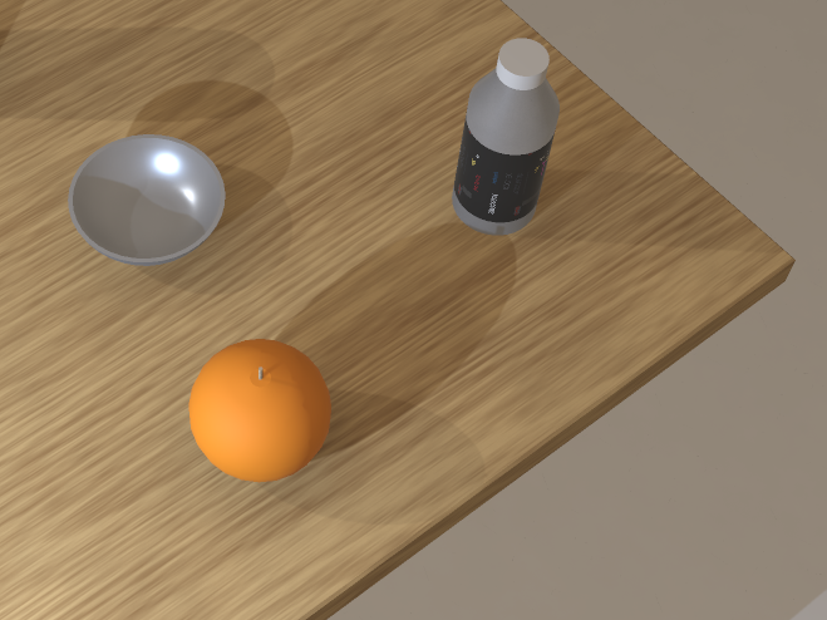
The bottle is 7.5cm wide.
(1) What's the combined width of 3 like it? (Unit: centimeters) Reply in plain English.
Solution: Going by the figure you gave, it's 22.5cm.
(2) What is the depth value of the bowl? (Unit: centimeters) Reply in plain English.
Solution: That's 151.7cm.
